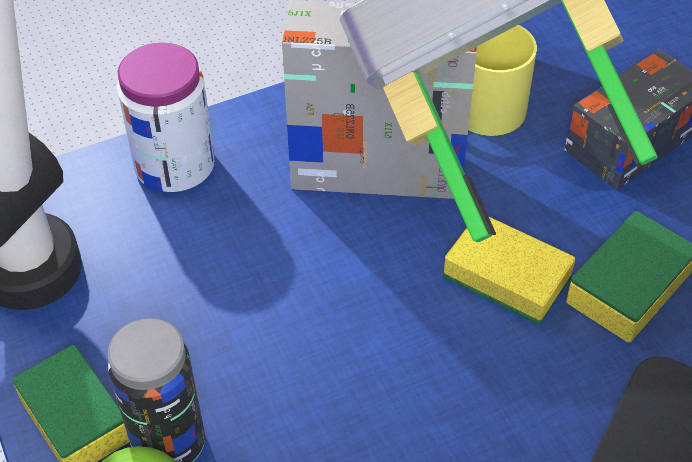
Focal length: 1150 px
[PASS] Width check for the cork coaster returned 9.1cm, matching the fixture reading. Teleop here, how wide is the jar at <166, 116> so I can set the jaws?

approx. 7.8cm

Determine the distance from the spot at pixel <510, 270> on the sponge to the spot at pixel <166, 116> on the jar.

approx. 34.2cm

